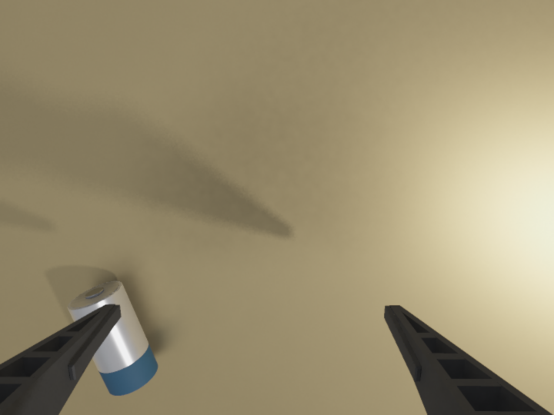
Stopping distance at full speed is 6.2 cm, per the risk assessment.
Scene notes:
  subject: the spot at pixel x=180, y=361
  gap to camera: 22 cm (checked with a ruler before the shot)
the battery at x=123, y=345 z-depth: 19.2 cm
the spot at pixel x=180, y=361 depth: 22 cm
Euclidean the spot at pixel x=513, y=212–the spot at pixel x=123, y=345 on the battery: 19.6 cm
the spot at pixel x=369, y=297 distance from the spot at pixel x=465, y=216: 6.1 cm
